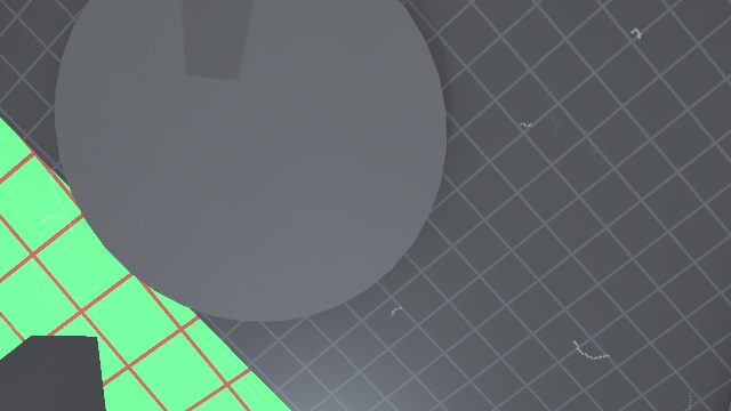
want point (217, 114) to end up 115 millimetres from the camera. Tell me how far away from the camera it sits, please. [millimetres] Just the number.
145
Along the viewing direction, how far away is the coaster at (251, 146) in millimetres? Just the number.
146
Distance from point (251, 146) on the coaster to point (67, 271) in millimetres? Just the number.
62
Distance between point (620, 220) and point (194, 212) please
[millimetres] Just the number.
98
